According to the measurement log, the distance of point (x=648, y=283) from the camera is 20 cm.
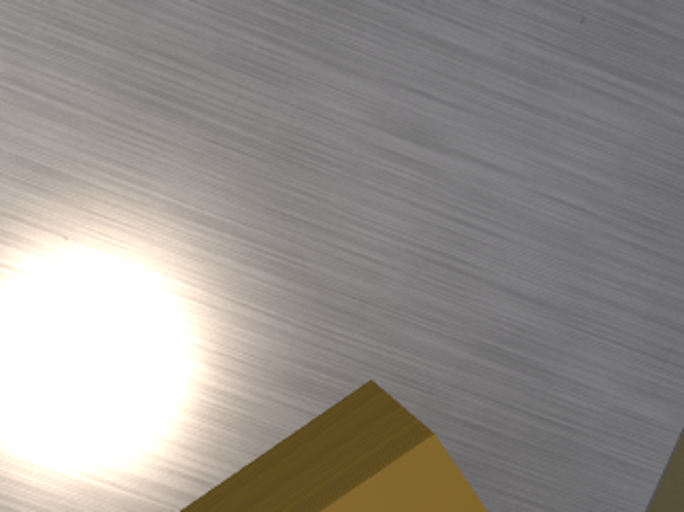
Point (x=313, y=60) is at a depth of 18.5 cm.
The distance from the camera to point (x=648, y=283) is 20 cm.
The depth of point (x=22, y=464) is 17.6 cm.
